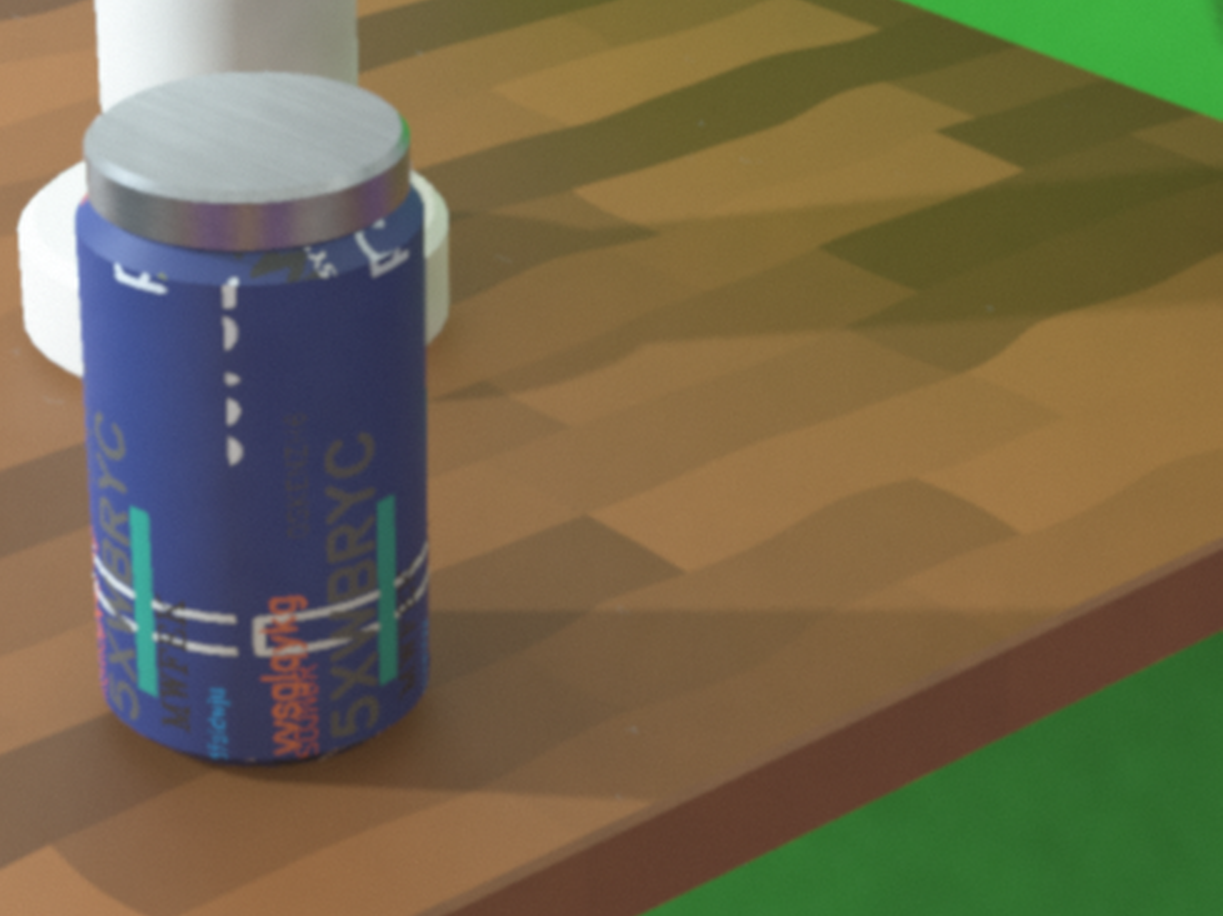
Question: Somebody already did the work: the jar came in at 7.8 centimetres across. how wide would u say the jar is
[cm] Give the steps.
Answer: Actual size ≈ 7.8 cm (your figure)
Answer: 7.8 cm
